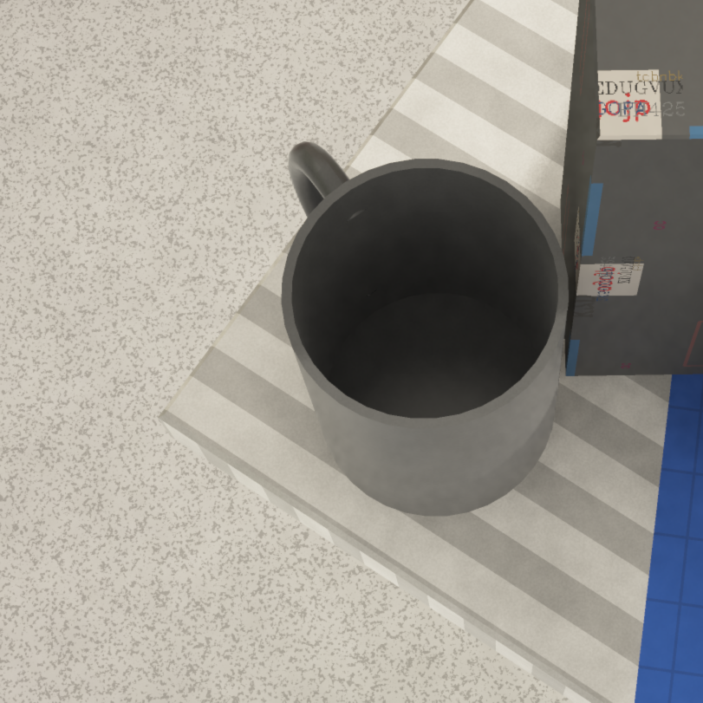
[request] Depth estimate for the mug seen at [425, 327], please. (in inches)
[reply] approximately 24.2 in
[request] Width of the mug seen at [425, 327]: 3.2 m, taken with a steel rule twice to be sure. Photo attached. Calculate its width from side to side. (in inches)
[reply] I think there's been a mix-up: it looks like 3.2 in, not 3.2 m.
